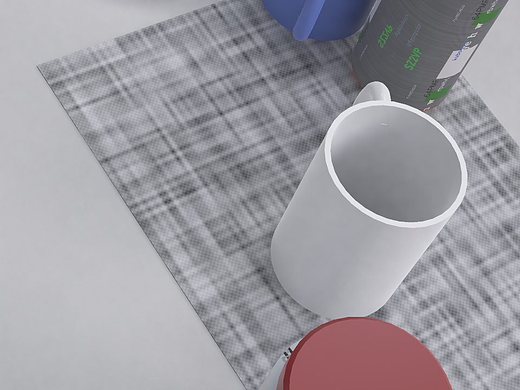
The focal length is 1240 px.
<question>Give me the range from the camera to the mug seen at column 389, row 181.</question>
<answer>It's roughly 67.9cm from the lens.</answer>
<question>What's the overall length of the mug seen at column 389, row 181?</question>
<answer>It measures roughly 12.5cm.</answer>
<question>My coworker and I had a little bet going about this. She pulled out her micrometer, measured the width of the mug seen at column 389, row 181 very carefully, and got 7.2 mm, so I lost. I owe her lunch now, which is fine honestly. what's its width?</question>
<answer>About 7.2cm, going by the photo. Is 7.2 mm a typo?</answer>
